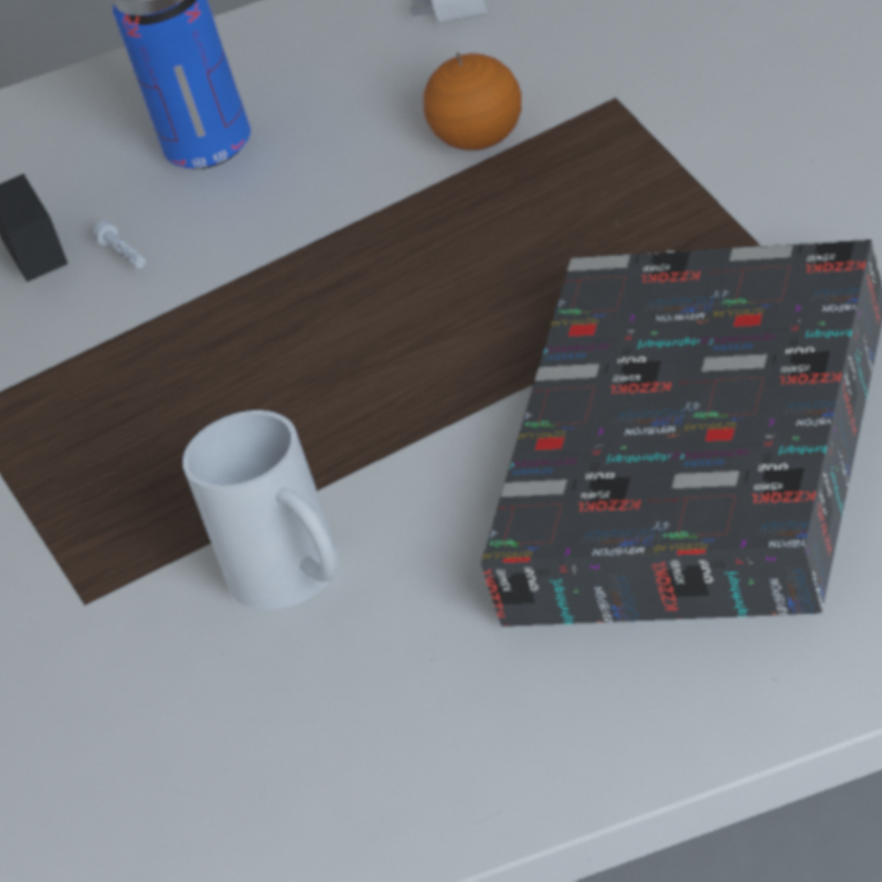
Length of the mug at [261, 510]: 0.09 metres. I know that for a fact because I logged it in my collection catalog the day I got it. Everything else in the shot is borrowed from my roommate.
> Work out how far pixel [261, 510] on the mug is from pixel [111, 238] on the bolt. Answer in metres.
0.32
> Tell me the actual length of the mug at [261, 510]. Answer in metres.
0.09
